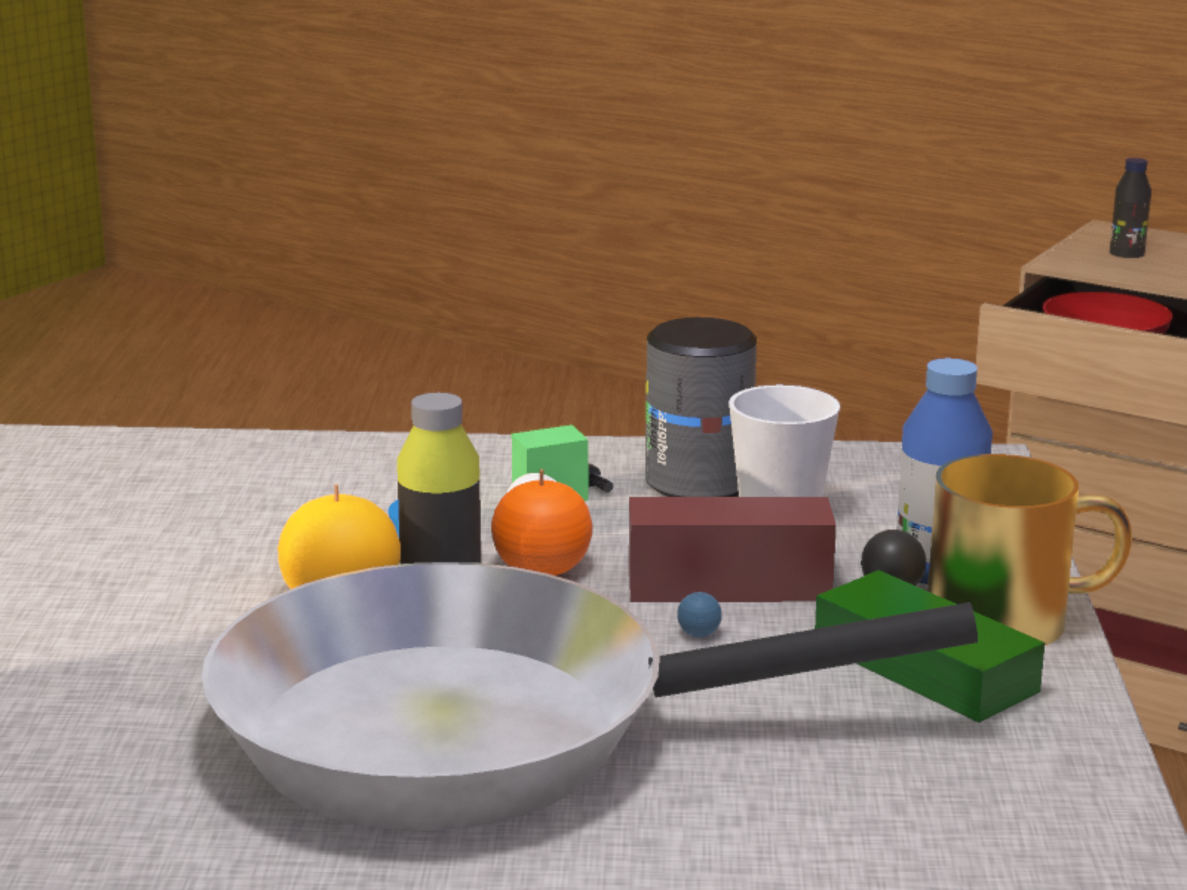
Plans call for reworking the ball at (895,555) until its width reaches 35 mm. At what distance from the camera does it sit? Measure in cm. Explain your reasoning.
Real size ≈ 3.7 cm
Edge pixels: (864, 548), (925, 561)
Apparent size = √((925 − 864)² + (561 − 548)²) = 62 px
Focal length ≈ 2050 px
Depth = focal length × real size / apparent size = 2050 × 3.7 / 62 = 122.3 cm
